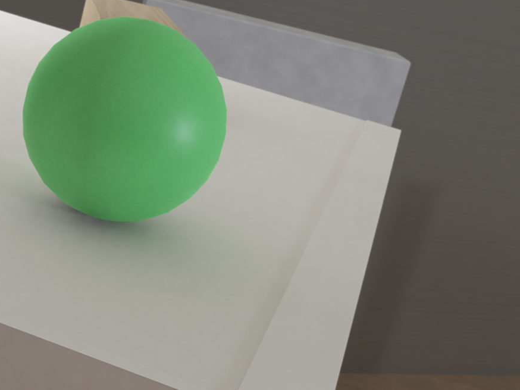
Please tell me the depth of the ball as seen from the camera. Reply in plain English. The ball sits 21.4 cm from the camera.
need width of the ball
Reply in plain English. Width-wise, the ball comes in at 4.6 cm.
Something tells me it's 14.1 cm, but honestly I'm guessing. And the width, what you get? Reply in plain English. For the ball, the width is 4.6 cm.
